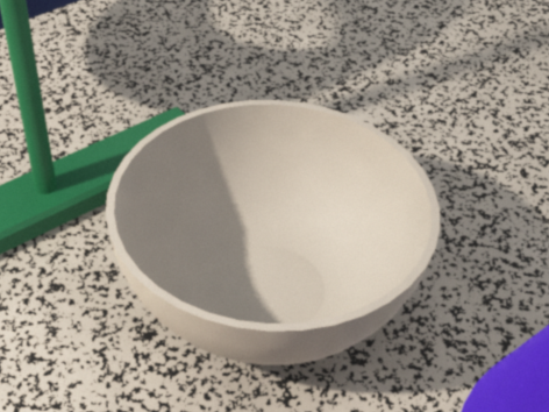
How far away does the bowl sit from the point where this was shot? 38.6 cm
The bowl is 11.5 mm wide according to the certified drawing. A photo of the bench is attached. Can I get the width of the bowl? That 11.5 mm doesn't fit this picture. I'd estimate 11.5 cm.
